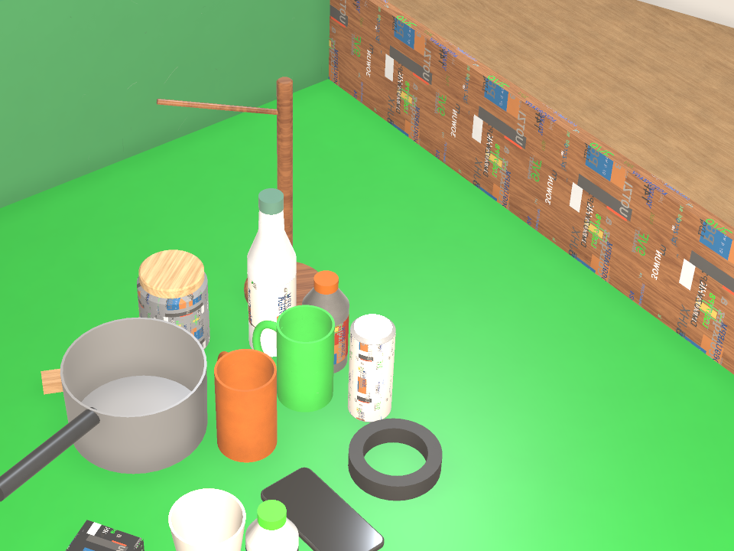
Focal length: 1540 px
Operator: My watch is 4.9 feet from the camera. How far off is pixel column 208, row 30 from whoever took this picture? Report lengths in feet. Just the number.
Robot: 7.3
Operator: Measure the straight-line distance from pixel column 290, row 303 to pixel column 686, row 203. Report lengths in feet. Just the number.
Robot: 1.7
